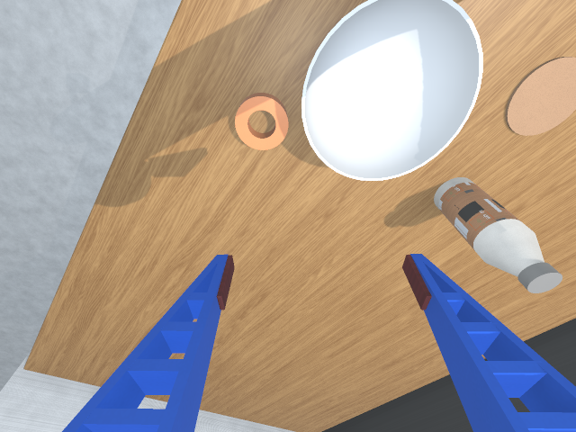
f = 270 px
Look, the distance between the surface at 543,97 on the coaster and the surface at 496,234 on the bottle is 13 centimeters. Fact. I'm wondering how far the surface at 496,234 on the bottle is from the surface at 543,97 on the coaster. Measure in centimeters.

Straight-line distance, the surface at 543,97 on the coaster to the surface at 496,234 on the bottle: 13 centimeters.

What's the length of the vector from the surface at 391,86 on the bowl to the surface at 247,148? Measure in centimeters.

Going straight from the surface at 391,86 on the bowl to the surface at 247,148 covers 13 centimeters.

